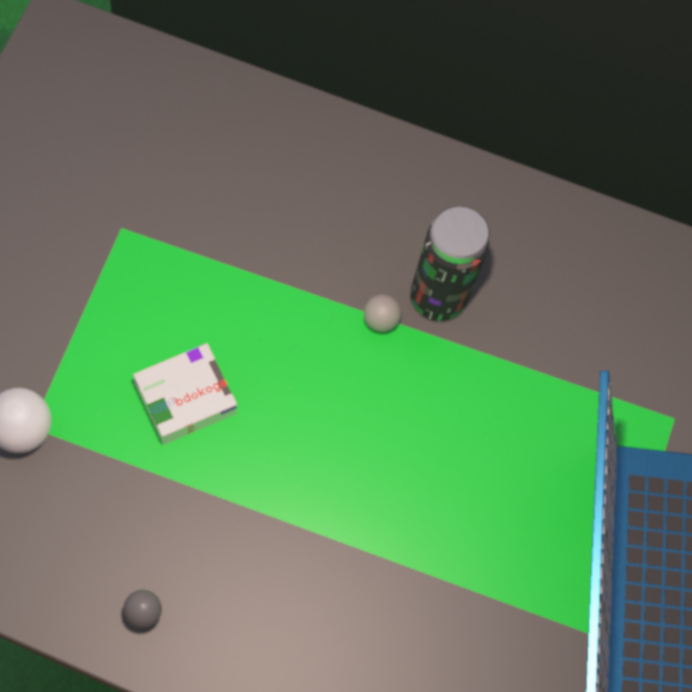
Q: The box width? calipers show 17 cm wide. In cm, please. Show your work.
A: Physical span ≈ 17.0 cm, as given
So the width is 17.0 cm.
